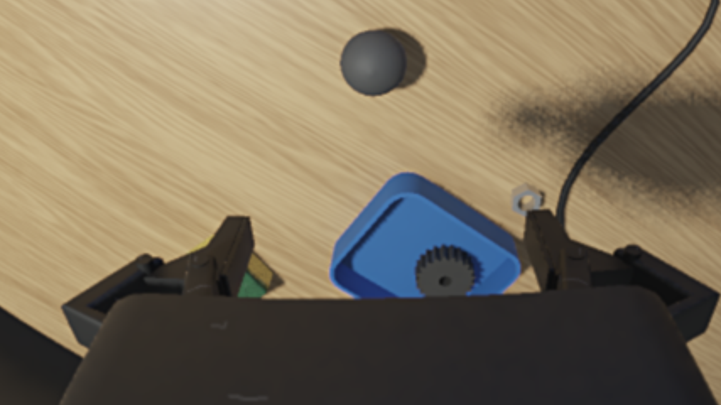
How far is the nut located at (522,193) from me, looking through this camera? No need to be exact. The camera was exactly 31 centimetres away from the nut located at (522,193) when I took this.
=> 31 centimetres
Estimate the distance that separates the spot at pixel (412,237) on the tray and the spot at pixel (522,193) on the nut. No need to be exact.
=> ~7 centimetres
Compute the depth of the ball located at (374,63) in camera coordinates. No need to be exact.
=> ~25 centimetres
